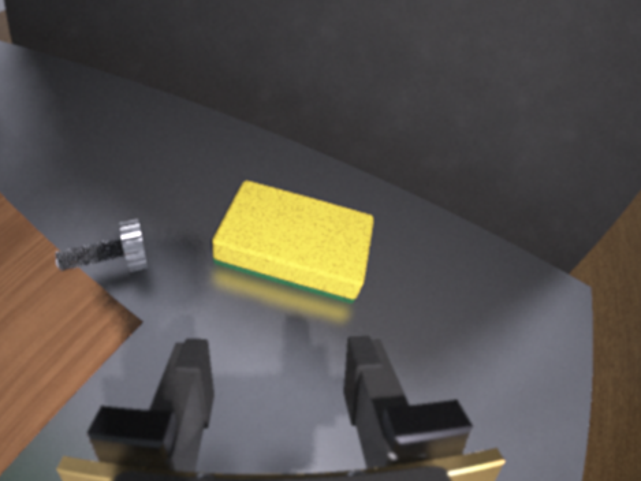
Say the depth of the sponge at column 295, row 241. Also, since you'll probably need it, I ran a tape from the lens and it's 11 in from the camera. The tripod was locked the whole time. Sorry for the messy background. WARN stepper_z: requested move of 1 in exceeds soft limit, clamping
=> It's 11 in away.
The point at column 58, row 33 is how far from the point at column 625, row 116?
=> 32.7 in
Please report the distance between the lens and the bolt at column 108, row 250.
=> That's 9.6 in.
